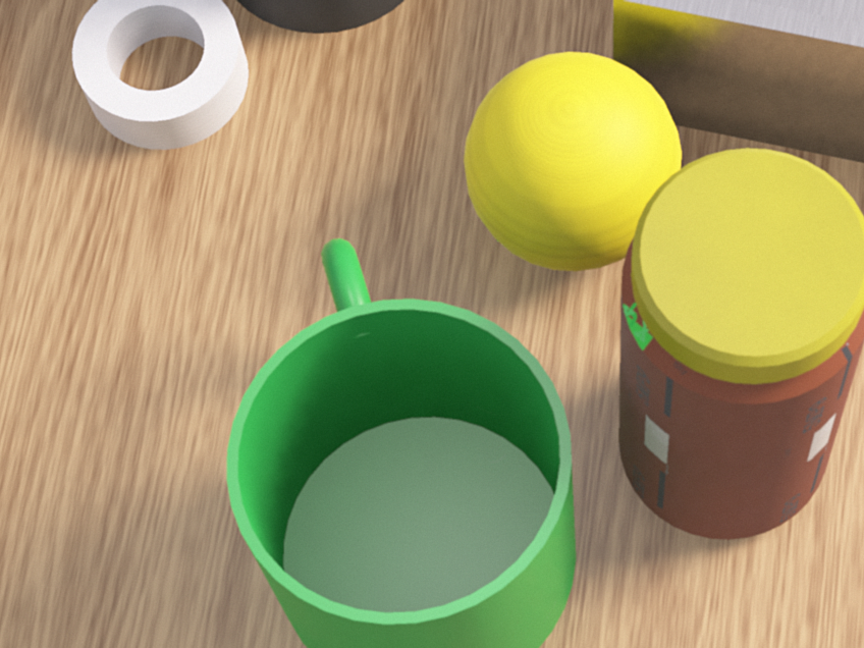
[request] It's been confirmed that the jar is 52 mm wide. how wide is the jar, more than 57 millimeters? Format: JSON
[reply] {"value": false}
